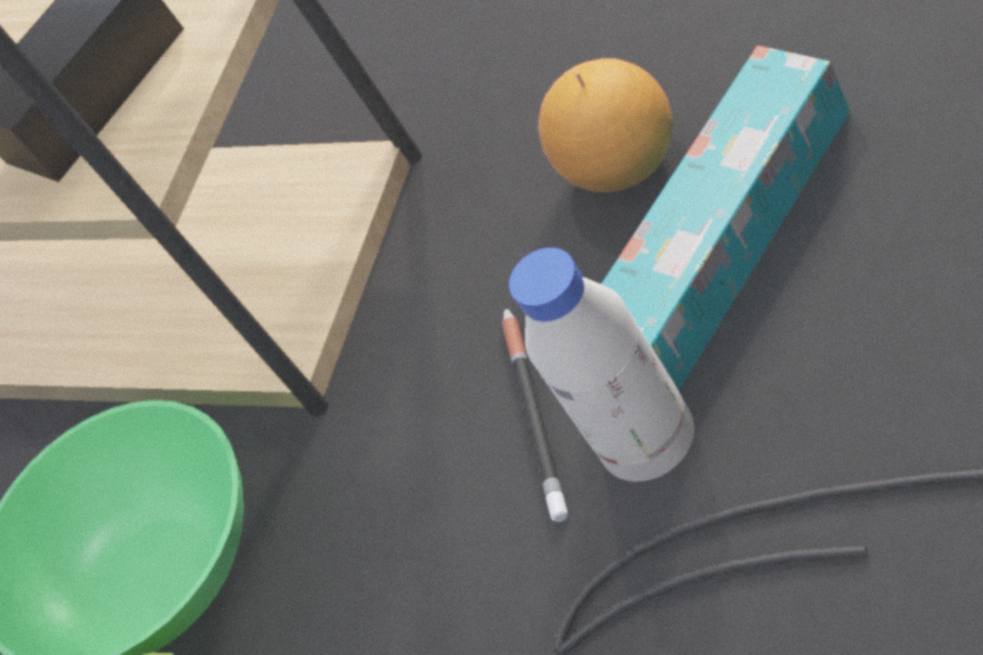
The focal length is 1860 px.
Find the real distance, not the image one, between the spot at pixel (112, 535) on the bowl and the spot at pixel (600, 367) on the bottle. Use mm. 318 mm.
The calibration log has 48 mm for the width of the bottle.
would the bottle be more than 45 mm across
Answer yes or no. Yes.
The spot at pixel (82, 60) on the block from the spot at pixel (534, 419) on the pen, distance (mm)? 280 mm.
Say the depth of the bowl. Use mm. 970 mm.
